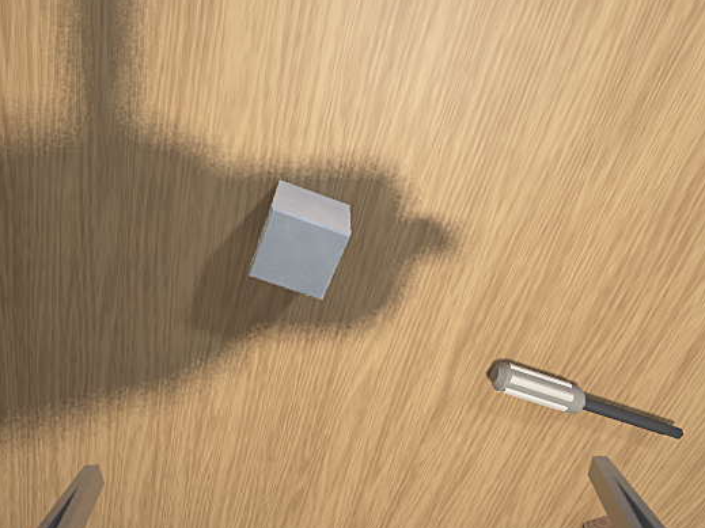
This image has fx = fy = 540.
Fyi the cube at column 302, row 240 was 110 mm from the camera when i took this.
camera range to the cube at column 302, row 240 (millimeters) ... 110
